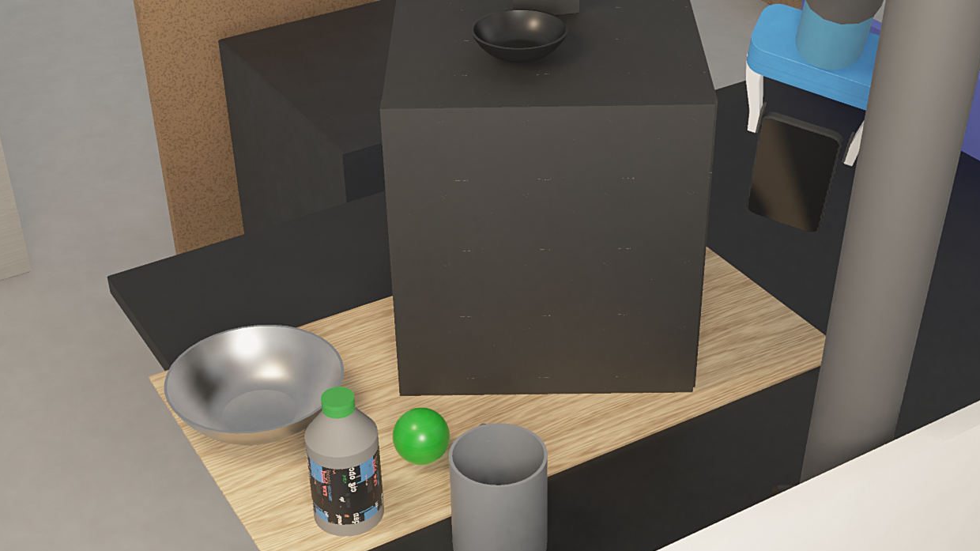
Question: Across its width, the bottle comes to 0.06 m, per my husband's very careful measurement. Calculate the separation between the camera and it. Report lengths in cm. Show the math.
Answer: Physical size ≈ 6.0 cm, as given
Opposite edges: (307, 465), (380, 457)
Apparent size = sqrt((380 - 307)^2 + (465 - 457)^2) = 73 px
Focal length ≈ 1450 px
Depth = focal length * physical size / apparent size = 1450 * 6.0 / 73 = 119.2 cm
